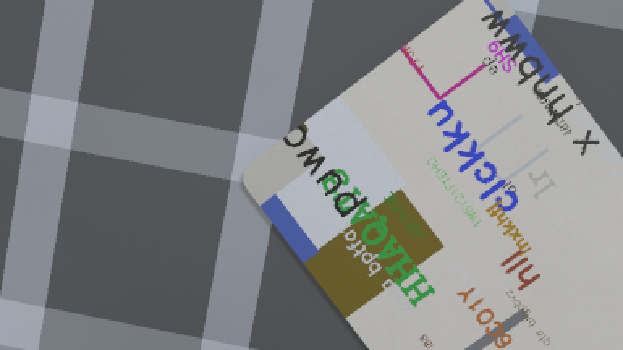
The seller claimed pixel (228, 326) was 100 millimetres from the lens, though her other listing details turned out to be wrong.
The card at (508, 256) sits 131 millimetres from the camera.
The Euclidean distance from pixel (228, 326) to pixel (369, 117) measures 44 millimetres.
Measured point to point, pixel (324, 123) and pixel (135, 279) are 43 millimetres apart.
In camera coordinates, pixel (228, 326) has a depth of 133 millimetres.
